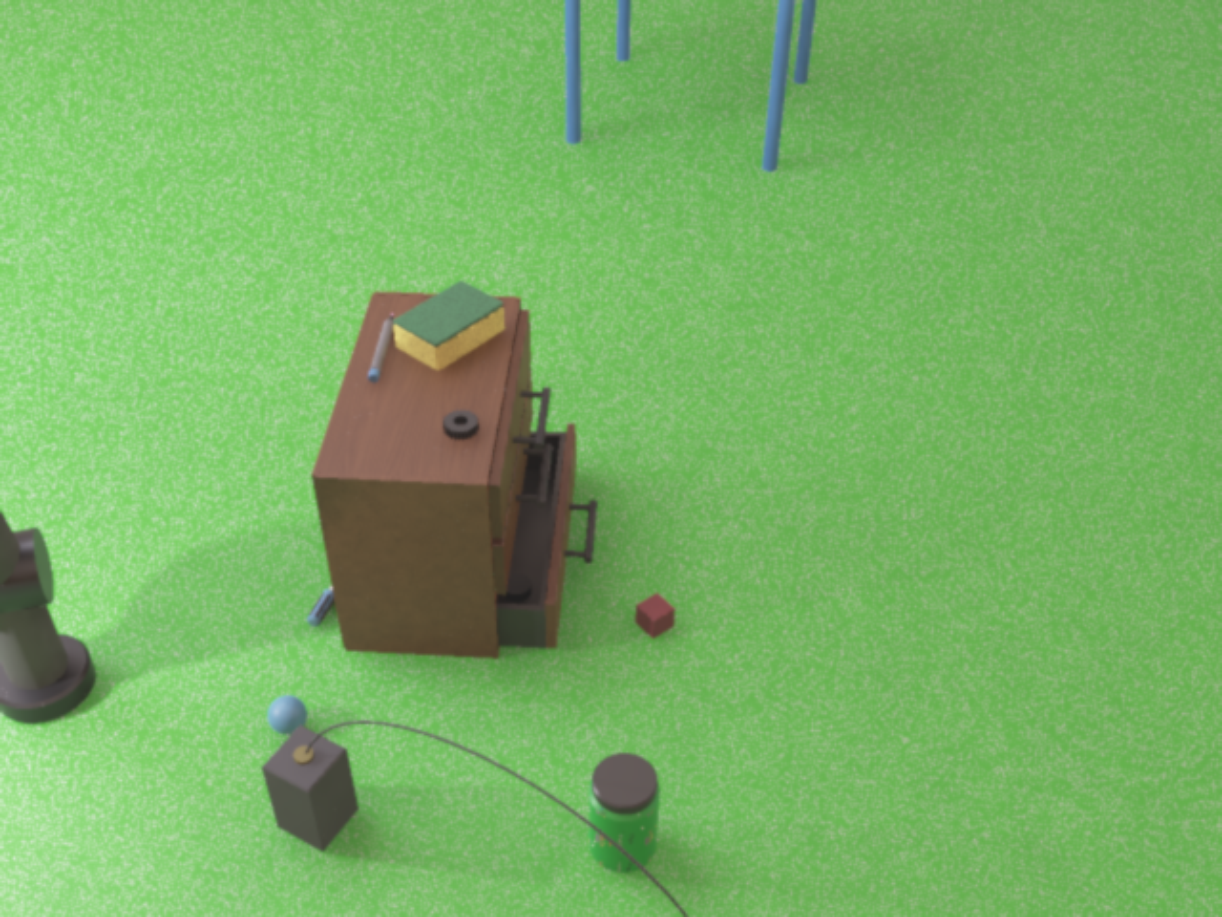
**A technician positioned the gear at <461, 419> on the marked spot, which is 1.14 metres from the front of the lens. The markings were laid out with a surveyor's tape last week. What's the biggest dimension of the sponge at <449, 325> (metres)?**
0.1 metres

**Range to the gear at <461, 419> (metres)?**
1.14 metres

